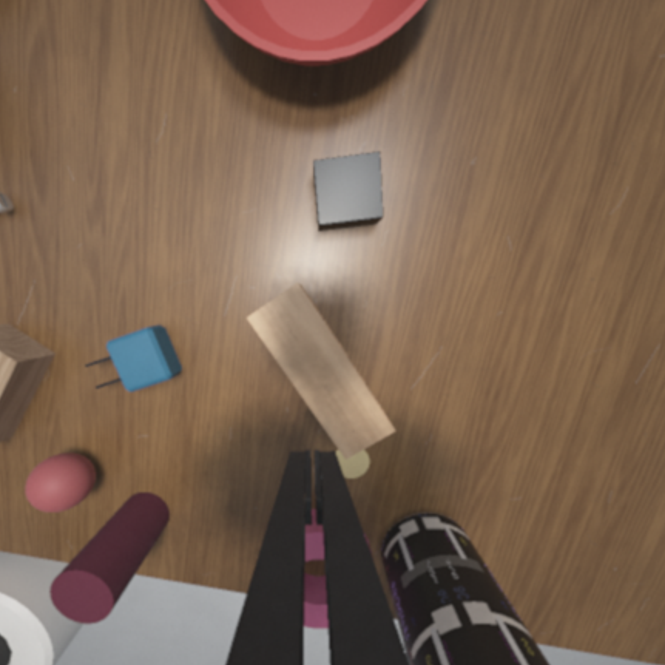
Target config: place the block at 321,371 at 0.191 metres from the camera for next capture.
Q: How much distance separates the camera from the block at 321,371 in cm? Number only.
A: 12.9
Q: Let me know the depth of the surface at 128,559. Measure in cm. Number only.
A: 13.2
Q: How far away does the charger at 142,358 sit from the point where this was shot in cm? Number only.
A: 14.5
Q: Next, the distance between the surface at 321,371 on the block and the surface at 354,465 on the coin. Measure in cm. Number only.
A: 7.9
